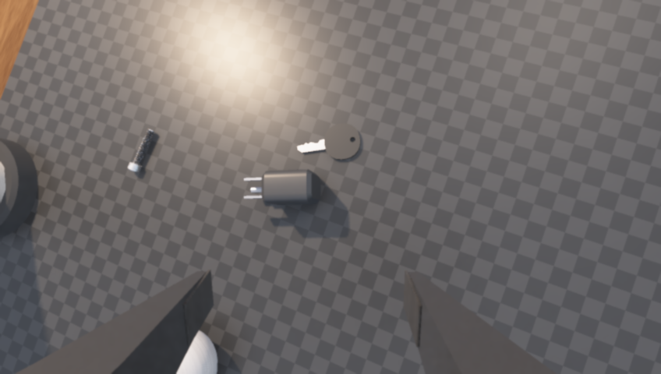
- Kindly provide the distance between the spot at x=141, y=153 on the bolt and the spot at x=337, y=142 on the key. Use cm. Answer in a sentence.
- The distance is about 16.1 cm.
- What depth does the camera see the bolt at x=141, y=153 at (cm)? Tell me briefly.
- 30.2 cm or so.
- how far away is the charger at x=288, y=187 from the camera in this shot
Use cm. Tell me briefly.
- 24.7 cm or so.
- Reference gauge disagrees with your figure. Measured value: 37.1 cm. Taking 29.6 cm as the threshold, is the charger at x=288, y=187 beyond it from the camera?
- yes
